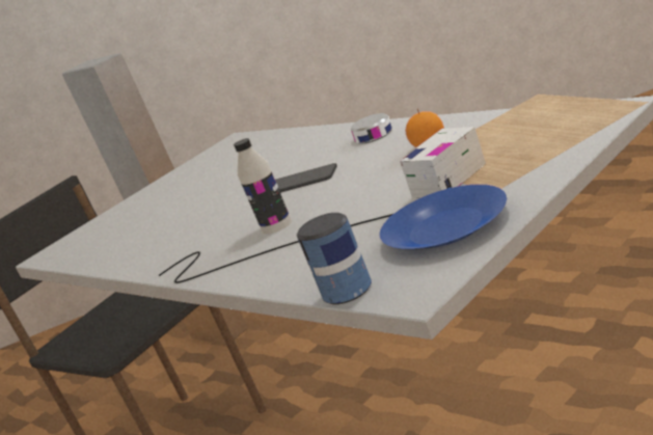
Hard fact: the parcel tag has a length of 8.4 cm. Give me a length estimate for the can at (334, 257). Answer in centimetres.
Approximately 12.5 cm
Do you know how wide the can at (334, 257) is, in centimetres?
Approximately 7.2 cm
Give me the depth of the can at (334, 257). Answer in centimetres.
Approximately 116.6 cm
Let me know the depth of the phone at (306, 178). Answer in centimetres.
Approximately 172.9 cm
